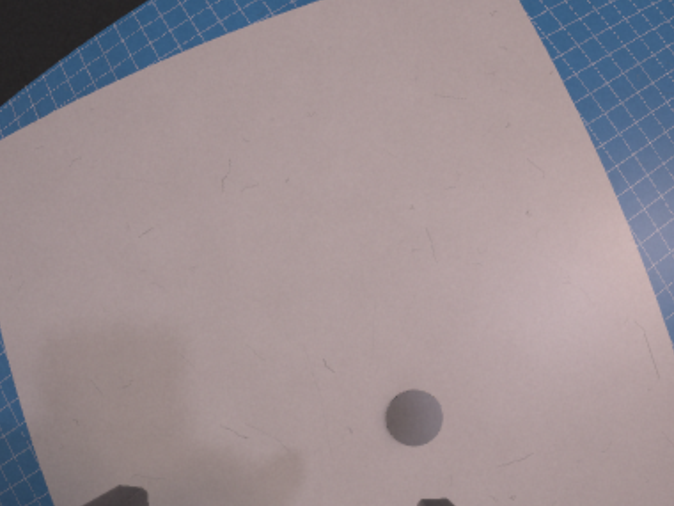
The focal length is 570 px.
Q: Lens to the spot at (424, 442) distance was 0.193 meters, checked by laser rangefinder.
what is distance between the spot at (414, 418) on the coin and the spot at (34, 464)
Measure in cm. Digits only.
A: 15.8
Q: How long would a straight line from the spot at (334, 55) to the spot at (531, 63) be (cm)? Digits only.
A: 8
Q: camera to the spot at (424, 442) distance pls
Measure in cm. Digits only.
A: 19.3
